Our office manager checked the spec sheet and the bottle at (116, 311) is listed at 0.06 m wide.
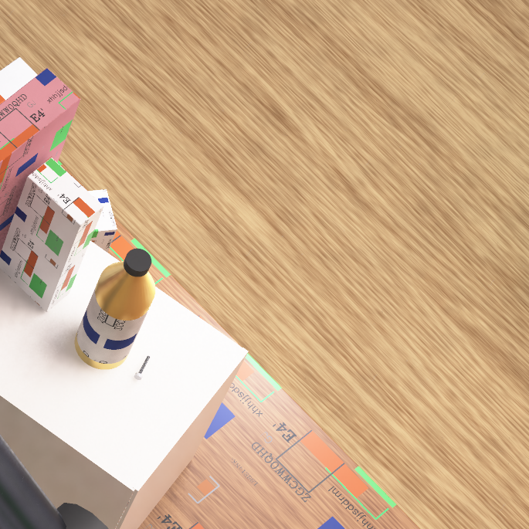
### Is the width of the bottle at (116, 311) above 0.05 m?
yes

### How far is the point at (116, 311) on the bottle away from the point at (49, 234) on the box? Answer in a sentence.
A string stretched from the point at (116, 311) on the bottle to the point at (49, 234) on the box would measure 0.11 m.

